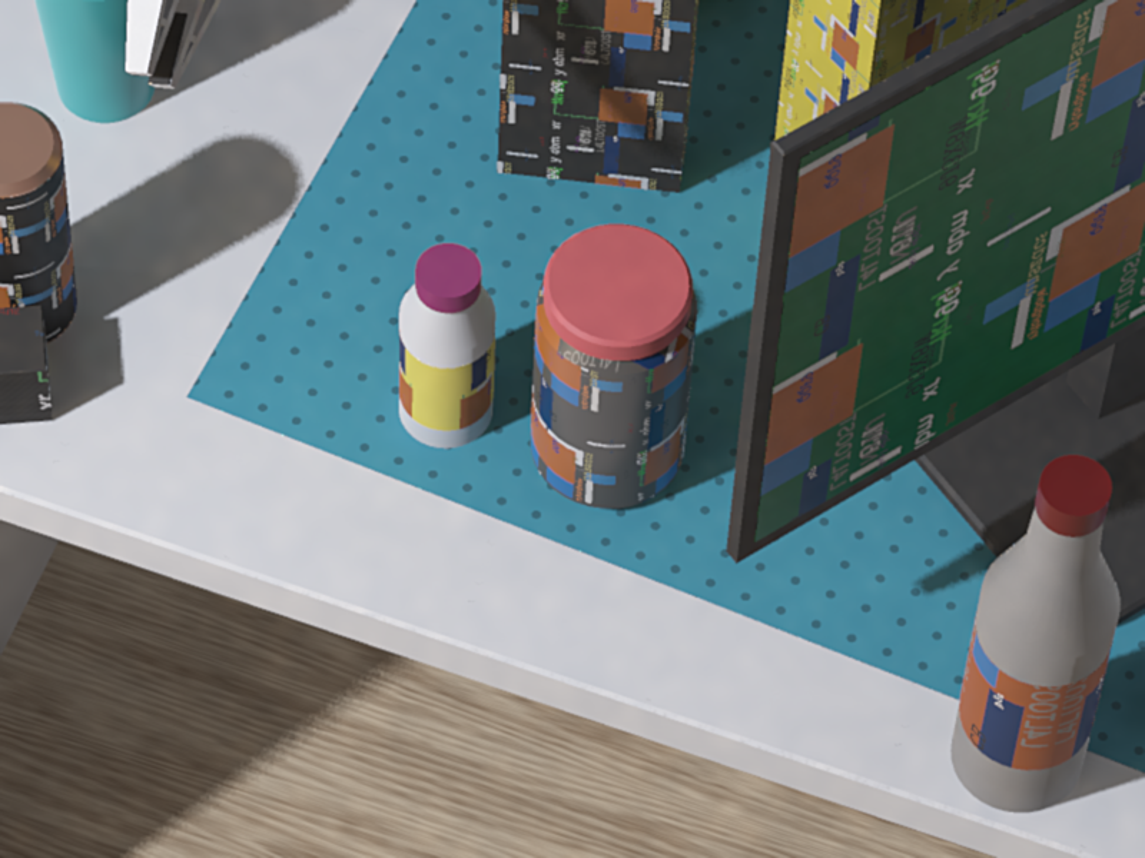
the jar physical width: 0.07 meters
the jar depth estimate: 2.24 meters
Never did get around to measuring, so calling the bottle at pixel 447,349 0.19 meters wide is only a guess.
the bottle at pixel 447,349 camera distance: 2.29 meters
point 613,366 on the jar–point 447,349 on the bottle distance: 0.09 meters
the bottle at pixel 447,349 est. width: 0.04 meters
